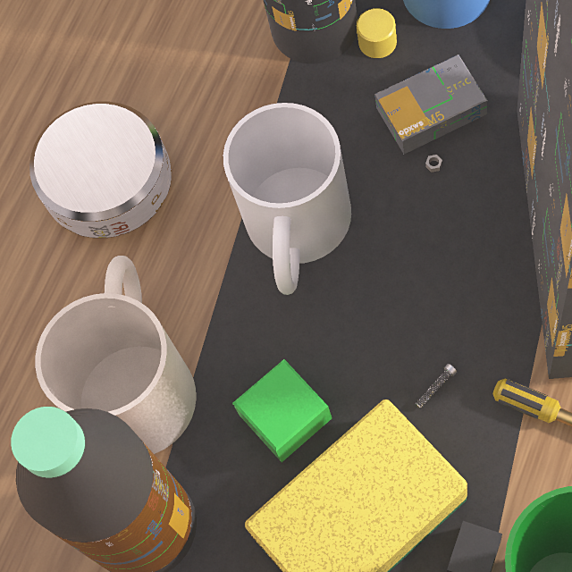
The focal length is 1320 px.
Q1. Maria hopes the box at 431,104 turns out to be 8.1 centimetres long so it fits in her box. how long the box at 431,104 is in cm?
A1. 6.5 centimetres or so.

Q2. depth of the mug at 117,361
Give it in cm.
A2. Close to 81.9 centimetres.

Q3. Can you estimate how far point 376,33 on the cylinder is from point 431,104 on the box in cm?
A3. approx 6.4 centimetres

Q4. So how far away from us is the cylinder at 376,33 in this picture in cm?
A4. Around 87.9 centimetres.

